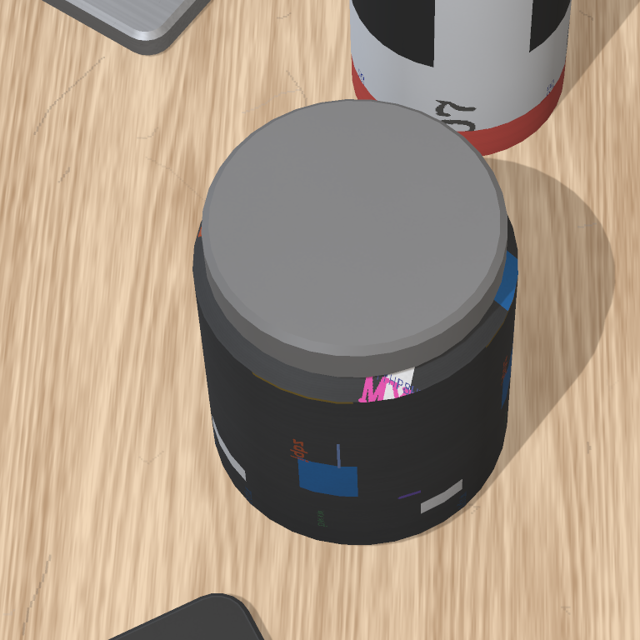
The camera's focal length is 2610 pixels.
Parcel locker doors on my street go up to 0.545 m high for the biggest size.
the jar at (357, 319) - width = 0.085 m
